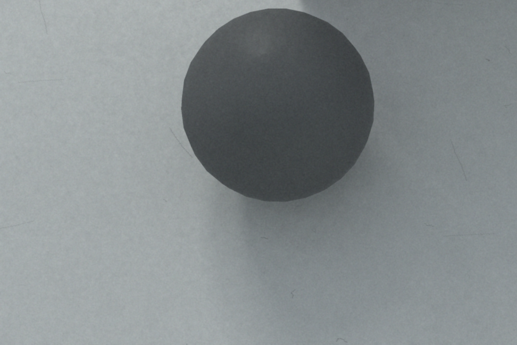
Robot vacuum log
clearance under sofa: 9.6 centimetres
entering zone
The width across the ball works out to 5.5 centimetres.
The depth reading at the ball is 32.4 centimetres.
